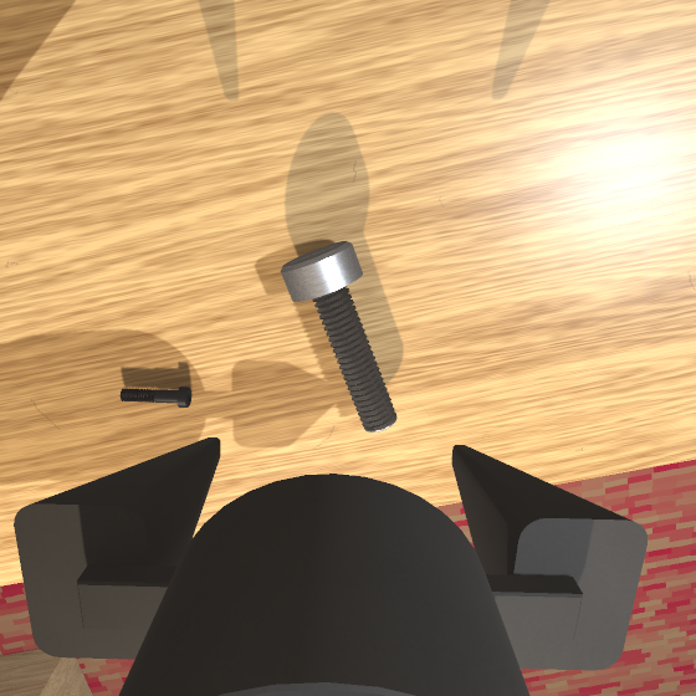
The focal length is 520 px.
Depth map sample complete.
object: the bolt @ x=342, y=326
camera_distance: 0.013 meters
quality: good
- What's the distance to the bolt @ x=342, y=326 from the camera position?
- 0.013 meters can't be right. It looks like about 0.208 meters.
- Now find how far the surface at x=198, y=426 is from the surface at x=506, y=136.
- Approximately 0.183 meters.
